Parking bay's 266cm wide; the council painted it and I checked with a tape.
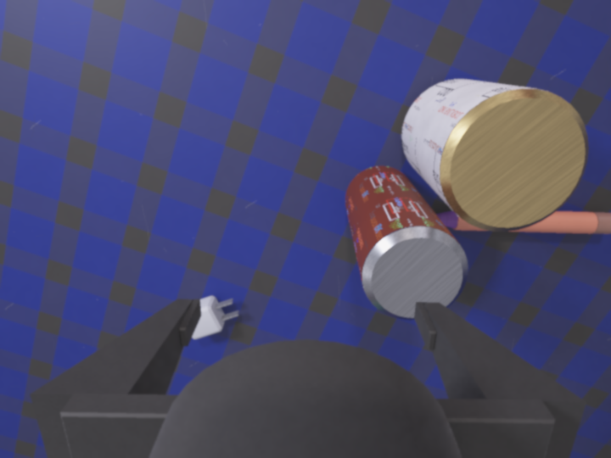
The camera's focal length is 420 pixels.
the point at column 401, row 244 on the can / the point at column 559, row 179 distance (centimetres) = 9
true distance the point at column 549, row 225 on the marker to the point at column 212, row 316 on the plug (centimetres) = 28
